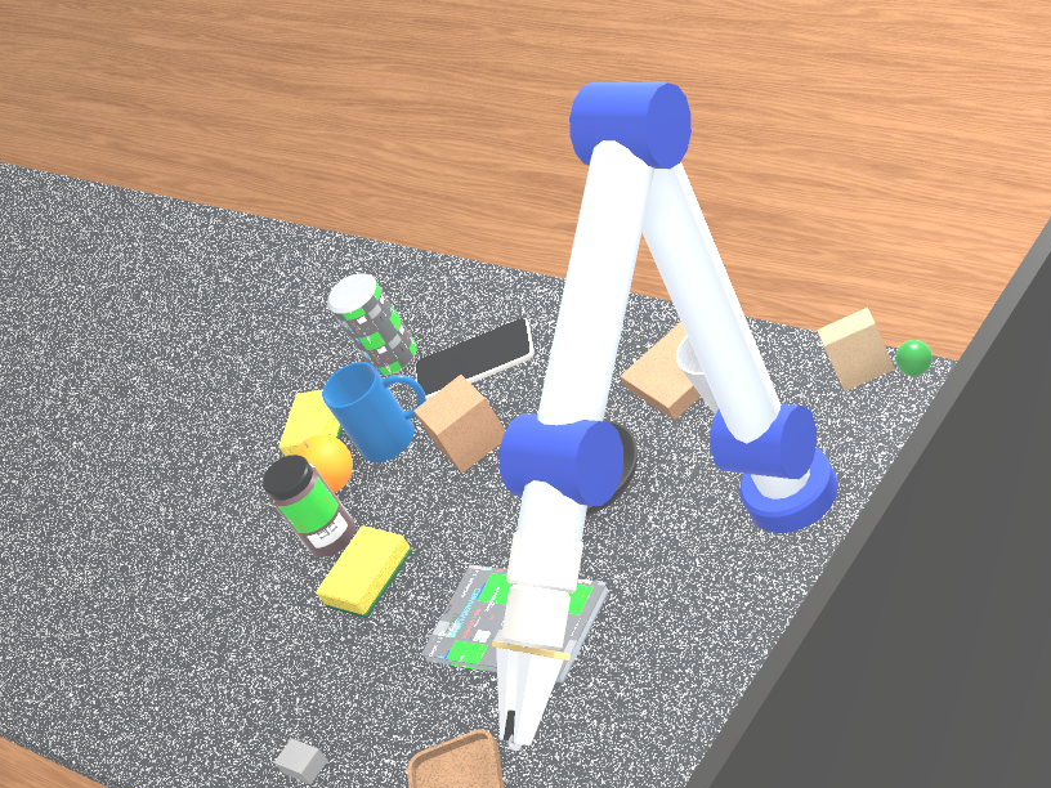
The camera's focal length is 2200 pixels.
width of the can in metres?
0.06
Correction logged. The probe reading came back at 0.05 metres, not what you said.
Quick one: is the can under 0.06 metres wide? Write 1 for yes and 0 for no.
1
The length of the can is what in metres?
0.11
